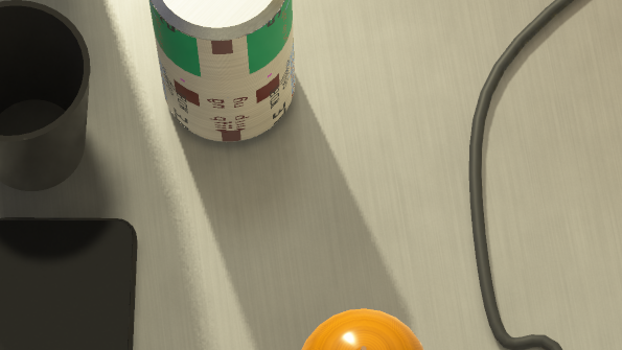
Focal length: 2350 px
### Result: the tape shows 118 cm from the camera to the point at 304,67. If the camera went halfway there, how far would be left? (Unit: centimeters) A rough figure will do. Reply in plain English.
Going by the figure you gave, it's 59 cm.

